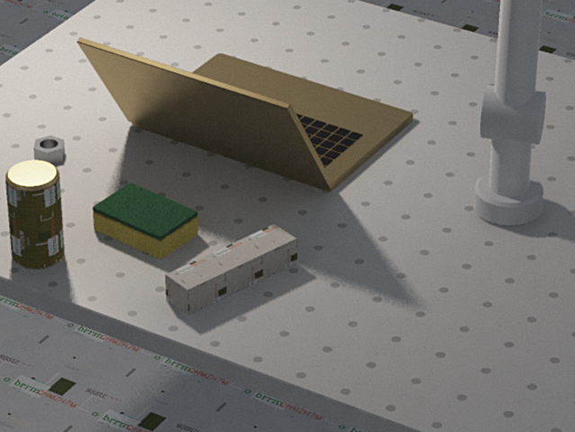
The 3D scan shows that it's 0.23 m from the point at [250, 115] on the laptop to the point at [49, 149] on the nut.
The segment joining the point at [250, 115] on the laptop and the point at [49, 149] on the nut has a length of 0.23 m.
